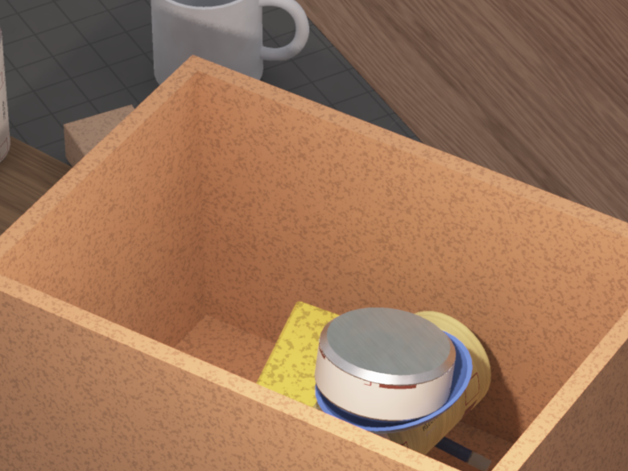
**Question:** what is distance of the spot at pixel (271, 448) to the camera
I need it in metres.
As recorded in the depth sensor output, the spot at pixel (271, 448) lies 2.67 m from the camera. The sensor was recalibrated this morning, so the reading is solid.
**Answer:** 2.67 m

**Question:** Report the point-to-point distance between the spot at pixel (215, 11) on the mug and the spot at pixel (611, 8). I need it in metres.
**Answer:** roughly 1.63 m

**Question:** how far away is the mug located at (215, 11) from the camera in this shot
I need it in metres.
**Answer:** roughly 3.28 m

